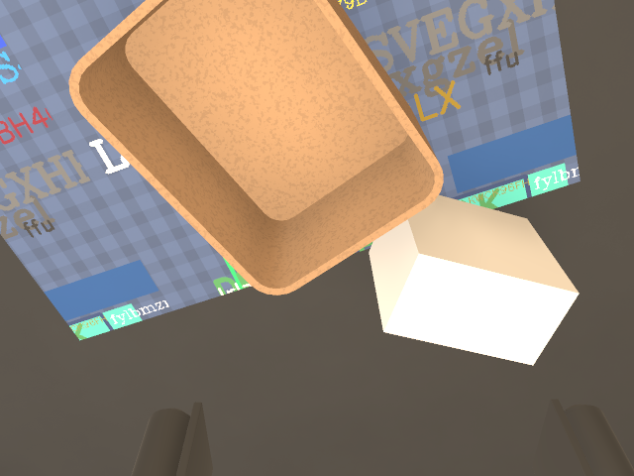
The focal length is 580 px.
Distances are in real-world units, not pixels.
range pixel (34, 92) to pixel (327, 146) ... 5.2in
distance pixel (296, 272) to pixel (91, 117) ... 3.9in
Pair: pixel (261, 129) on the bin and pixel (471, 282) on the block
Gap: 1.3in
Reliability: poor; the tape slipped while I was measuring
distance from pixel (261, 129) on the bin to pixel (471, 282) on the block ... 4.5in
